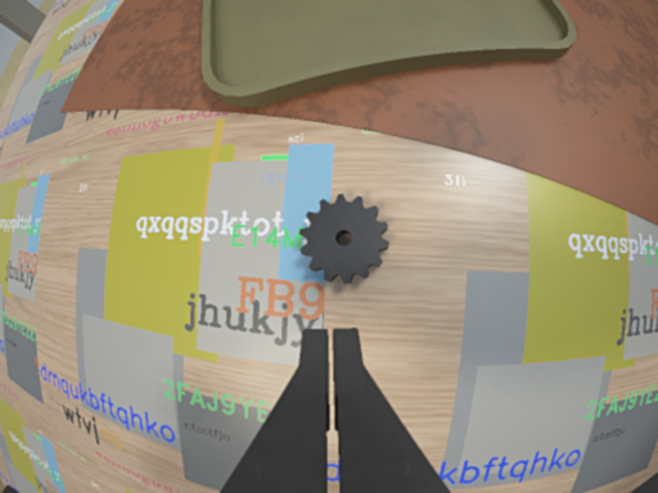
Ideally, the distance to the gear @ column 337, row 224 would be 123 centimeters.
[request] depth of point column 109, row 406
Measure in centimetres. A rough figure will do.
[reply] Looks like 17 centimeters.
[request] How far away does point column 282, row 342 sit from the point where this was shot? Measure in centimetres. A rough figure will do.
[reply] About 16 centimeters.
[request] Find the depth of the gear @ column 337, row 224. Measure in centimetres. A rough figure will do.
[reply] Around 14 centimeters.
